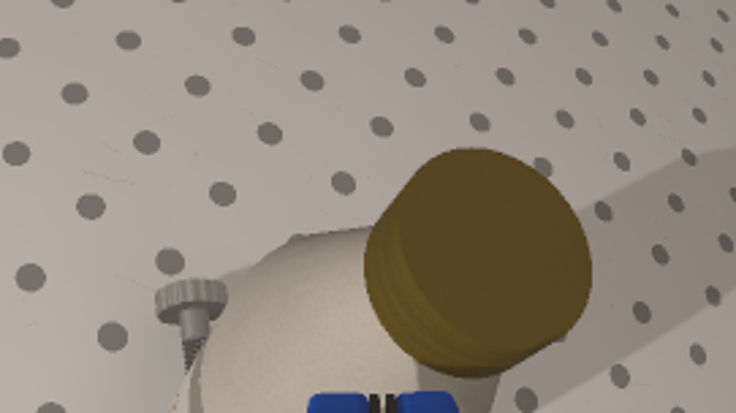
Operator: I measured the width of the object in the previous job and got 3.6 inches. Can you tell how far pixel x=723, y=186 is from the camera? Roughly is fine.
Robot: approx. 16 inches
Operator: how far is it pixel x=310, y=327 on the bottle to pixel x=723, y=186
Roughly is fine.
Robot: approx. 14 inches
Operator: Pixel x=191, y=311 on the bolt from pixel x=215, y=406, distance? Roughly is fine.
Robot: approx. 5 inches
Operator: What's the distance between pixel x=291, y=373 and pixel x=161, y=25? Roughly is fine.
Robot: approx. 9 inches
